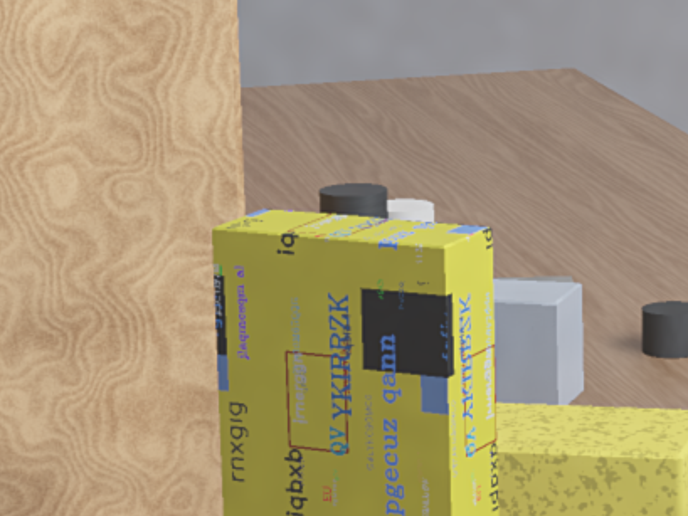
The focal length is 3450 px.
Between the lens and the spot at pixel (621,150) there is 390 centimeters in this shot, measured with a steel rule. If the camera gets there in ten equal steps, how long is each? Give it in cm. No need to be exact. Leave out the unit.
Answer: 39
